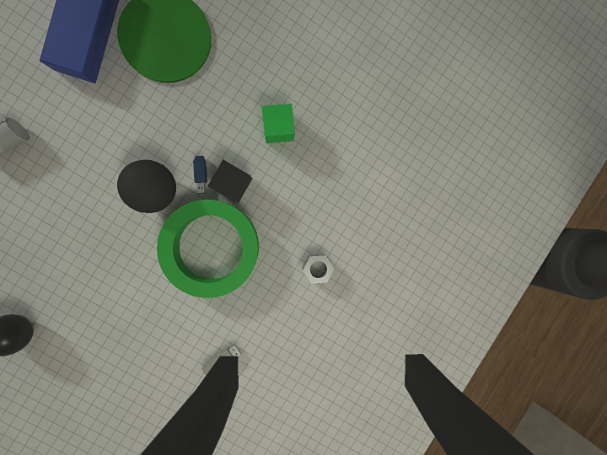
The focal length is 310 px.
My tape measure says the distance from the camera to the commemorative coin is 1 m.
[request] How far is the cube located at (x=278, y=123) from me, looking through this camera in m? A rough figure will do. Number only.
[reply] 0.34
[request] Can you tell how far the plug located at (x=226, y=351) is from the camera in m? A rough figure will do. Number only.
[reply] 0.37
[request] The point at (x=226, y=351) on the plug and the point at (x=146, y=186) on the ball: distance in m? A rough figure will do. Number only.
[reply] 0.21
